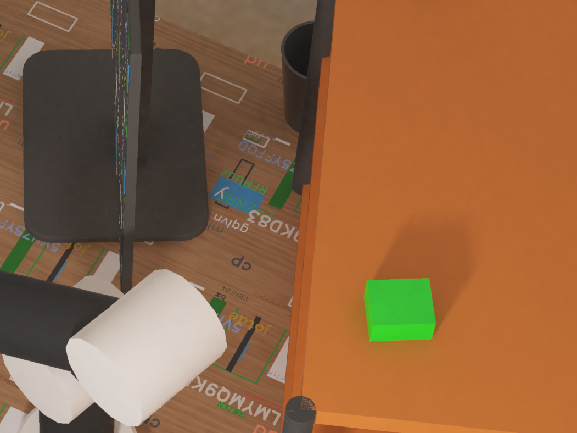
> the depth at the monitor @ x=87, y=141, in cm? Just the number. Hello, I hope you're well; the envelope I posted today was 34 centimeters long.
214
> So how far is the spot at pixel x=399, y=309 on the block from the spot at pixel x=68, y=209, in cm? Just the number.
59
